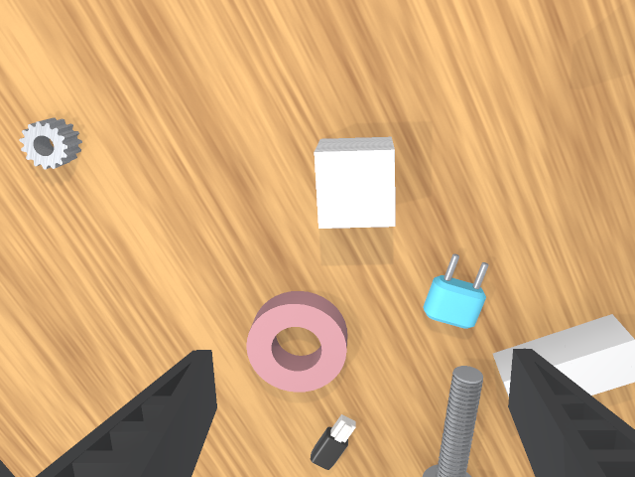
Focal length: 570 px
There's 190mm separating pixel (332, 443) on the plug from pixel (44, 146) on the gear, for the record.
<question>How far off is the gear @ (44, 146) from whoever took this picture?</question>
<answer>248mm</answer>
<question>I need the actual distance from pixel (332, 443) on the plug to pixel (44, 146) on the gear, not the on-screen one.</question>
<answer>190mm</answer>
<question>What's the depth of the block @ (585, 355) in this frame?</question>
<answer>239mm</answer>
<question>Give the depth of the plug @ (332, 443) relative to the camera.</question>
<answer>283mm</answer>
